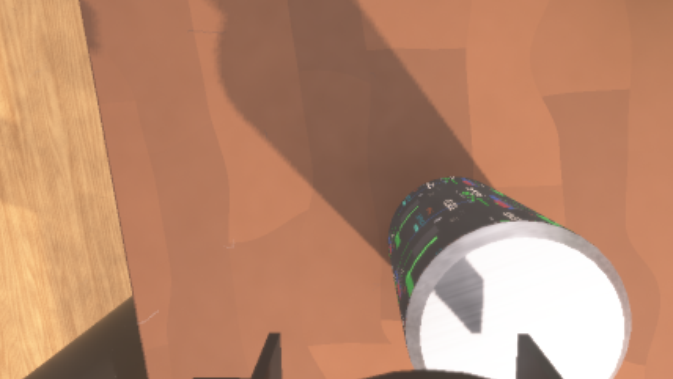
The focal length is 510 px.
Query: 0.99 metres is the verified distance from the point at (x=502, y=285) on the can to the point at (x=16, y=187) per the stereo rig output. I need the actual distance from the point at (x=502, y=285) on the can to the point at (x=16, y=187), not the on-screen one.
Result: Straight line: 0.99 metres.
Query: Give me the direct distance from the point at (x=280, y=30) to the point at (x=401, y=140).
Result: I get 0.081 metres.
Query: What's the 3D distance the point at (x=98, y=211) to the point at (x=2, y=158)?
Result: I get 0.192 metres.
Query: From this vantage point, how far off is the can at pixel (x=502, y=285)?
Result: That's 0.146 metres.
